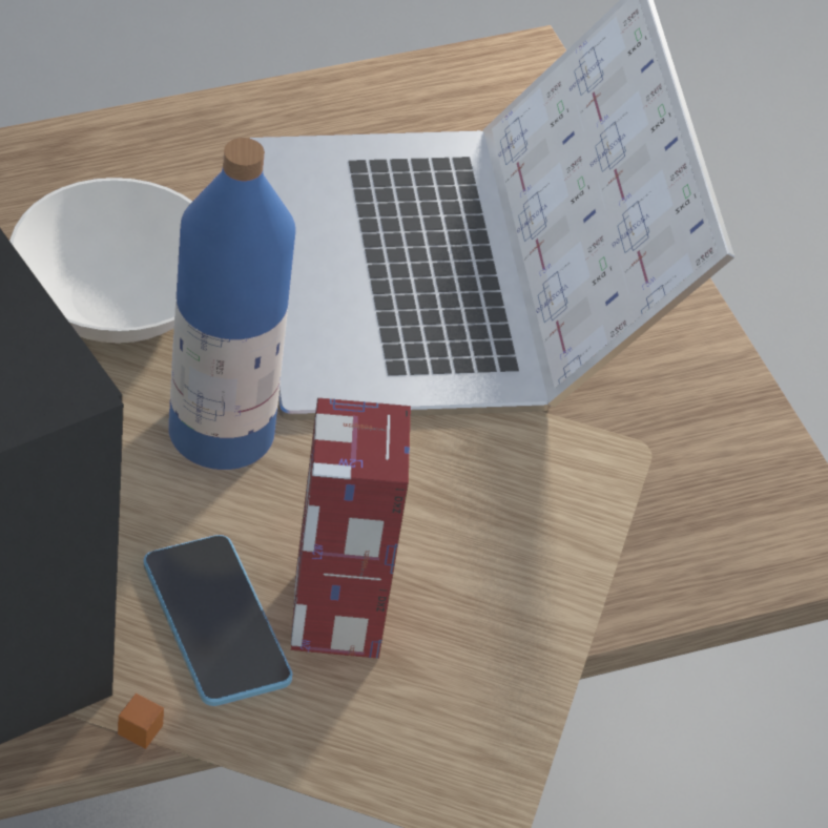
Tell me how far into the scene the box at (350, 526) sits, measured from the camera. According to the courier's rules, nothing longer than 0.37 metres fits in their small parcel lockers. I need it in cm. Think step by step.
Physical size: about 7.1 cm
Endpoints: (302, 522), (400, 533)
Size in the image = sqrt((400 - 302)^2 + (533 - 522)^2) = 99 px
Focal length: about 2580 px
Depth = focal length * physical size / size in the image = 2580 * 7.1 / 99 = 185.0 cm
